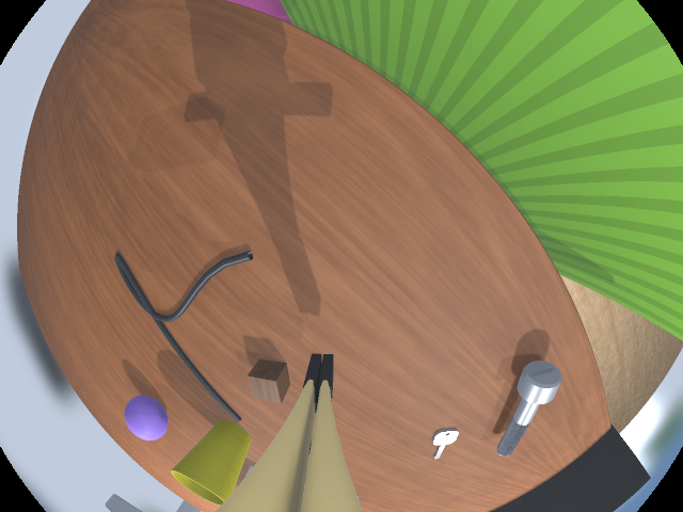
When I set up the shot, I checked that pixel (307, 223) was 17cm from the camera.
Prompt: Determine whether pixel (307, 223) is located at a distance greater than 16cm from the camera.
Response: yes

